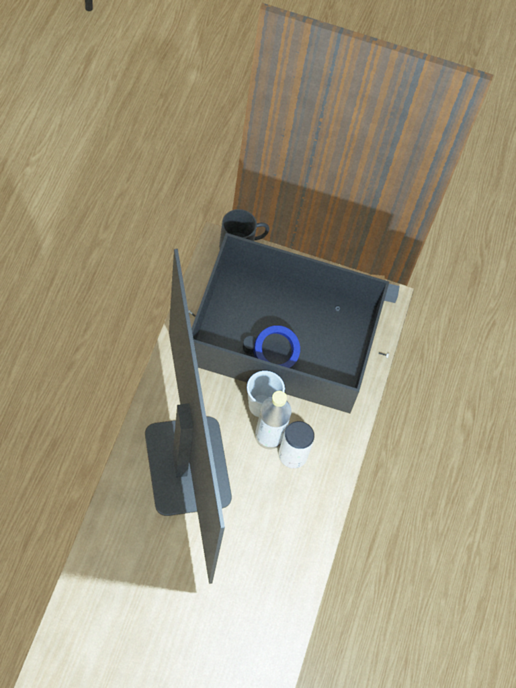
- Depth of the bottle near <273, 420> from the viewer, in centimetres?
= 252
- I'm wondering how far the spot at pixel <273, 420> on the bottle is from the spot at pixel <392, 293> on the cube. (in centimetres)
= 52
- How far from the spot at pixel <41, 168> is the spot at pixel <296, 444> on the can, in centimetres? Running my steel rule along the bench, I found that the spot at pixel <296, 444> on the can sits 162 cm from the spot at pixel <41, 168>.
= 162
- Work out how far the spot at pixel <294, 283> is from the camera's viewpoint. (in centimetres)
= 267
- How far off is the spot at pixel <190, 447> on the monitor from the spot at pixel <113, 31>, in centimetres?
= 204
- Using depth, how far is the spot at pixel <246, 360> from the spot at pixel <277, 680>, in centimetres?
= 65
